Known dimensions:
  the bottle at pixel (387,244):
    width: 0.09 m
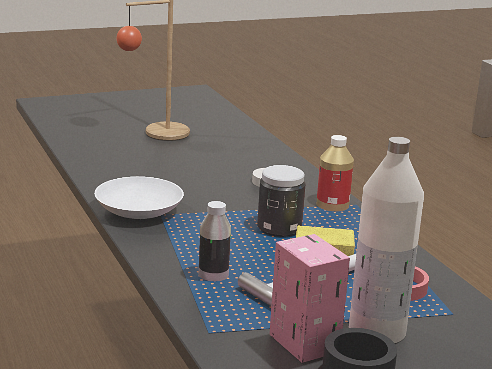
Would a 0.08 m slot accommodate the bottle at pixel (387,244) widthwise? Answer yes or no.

No

